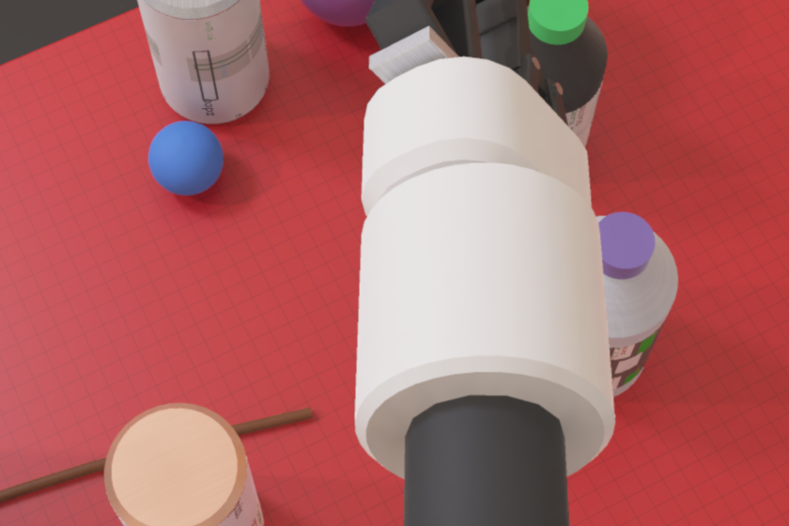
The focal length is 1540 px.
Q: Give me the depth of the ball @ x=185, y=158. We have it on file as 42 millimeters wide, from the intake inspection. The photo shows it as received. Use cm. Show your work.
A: True span = 4.2 cm (as stated)
Endpoints: (148, 158), (223, 158)
Span in pixels = 223 - 148 = 75 px
Depth = focal length × true span / span in pixels = 1540 × 4.2 / 75 = 86.2 cm
